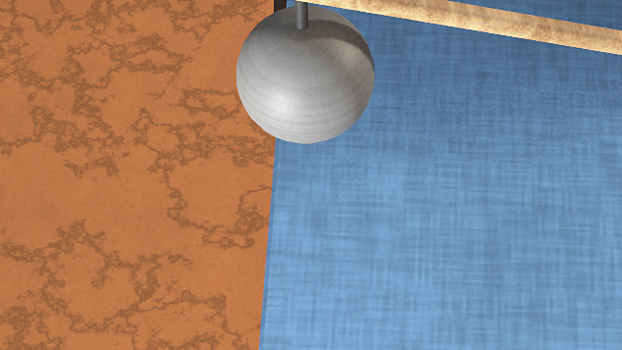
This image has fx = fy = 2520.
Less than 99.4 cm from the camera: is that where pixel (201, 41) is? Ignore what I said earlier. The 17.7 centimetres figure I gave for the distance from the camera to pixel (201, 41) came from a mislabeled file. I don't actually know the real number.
no
